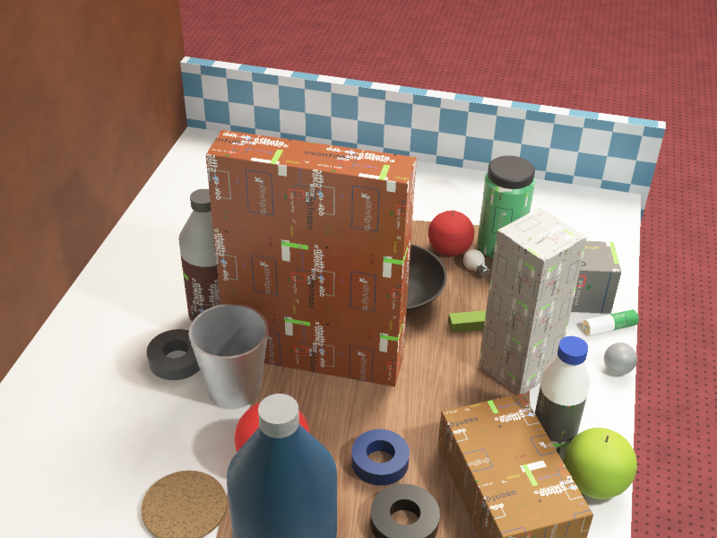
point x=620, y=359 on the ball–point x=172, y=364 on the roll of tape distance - 0.54 m
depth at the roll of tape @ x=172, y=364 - 1.15 m
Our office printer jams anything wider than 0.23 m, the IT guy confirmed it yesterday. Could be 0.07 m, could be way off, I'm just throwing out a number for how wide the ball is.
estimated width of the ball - 0.04 m
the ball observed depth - 1.15 m
